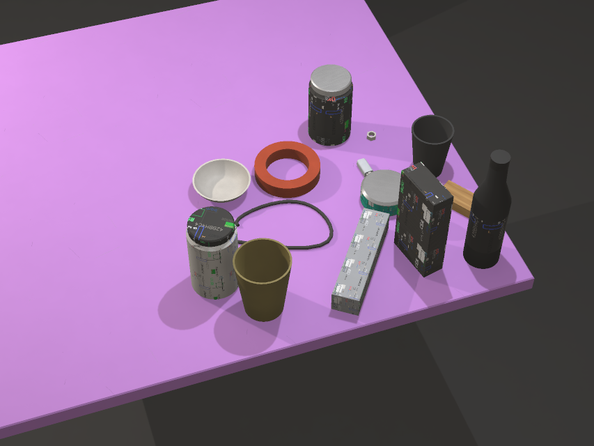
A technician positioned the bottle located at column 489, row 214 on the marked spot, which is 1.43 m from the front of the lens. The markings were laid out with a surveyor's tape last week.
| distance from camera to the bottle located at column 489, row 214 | 1.43 m |
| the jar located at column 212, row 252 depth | 1.4 m |
